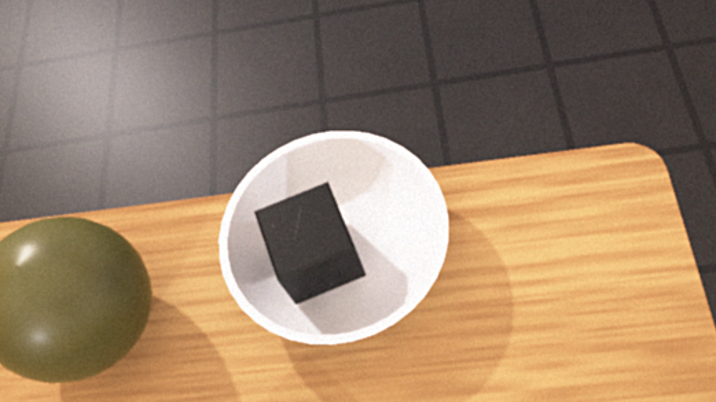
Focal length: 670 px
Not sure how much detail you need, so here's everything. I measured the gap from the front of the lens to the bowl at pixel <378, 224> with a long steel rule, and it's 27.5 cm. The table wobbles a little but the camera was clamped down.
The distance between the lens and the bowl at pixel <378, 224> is 27.5 cm.
